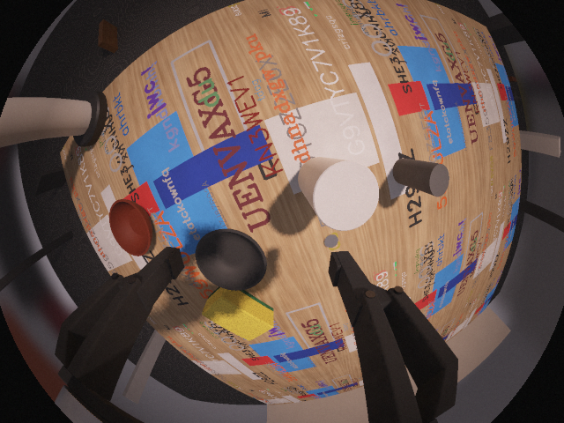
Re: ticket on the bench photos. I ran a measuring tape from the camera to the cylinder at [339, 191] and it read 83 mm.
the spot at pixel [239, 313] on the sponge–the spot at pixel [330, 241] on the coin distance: 108 mm
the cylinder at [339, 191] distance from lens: 83 mm
